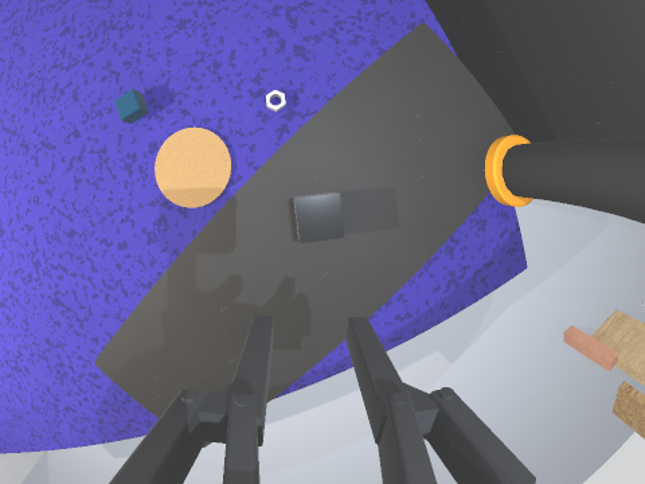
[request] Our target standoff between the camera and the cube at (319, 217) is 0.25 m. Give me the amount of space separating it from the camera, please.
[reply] Maybe 0.284 m.
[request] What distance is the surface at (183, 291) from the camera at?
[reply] I'd estimate 0.323 m.
